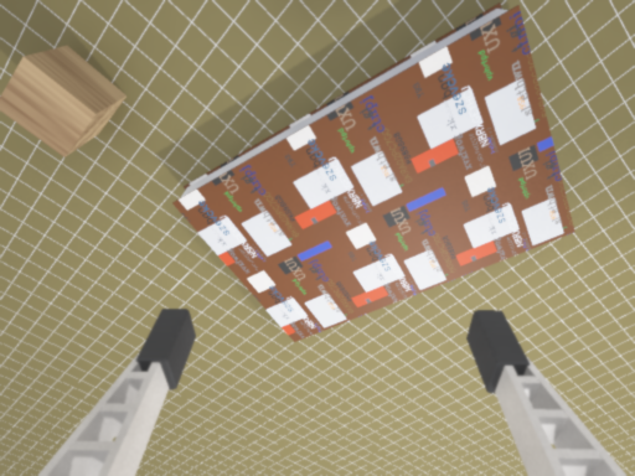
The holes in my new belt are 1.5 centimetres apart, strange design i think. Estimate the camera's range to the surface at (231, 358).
~31.9 centimetres
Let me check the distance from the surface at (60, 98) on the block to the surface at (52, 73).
~1.1 centimetres
